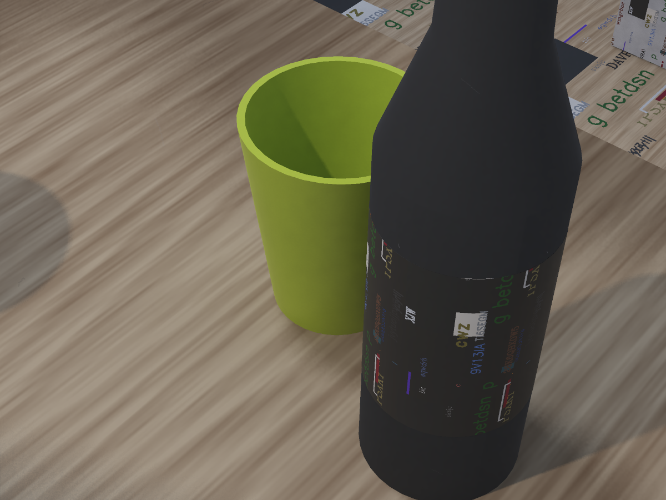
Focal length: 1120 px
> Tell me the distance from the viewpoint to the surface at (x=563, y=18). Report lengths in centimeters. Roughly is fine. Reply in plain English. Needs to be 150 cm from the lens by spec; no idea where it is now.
The surface at (x=563, y=18) sits 188 cm from the camera.
